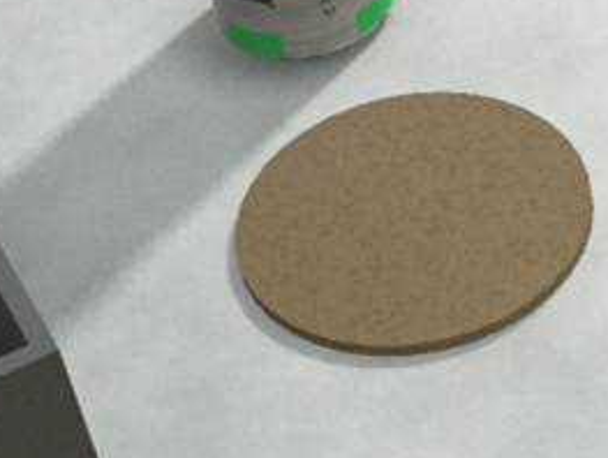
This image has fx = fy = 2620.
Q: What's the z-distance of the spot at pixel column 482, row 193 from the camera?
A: 69.6 centimeters.
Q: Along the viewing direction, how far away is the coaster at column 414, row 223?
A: 69.3 centimeters.
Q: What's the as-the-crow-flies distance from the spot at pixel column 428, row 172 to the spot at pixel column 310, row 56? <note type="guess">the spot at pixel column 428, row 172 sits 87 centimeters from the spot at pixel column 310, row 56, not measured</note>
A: 6.3 centimeters.
